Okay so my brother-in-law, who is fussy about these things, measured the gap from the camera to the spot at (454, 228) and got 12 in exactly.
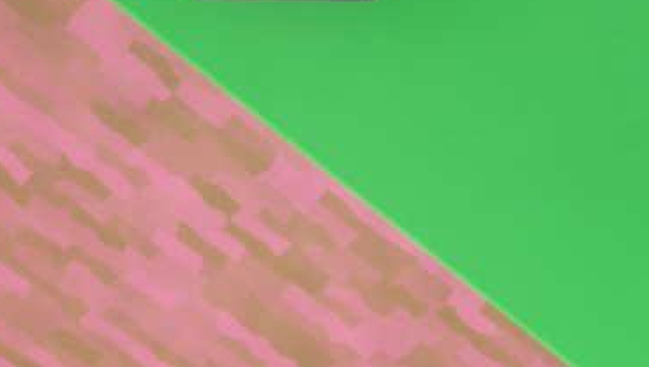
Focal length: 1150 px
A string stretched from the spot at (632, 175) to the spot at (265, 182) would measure 28.5 in.
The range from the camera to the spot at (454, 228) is 12 in.
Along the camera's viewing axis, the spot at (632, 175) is 11.6 in out.
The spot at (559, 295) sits 12.2 in from the camera.
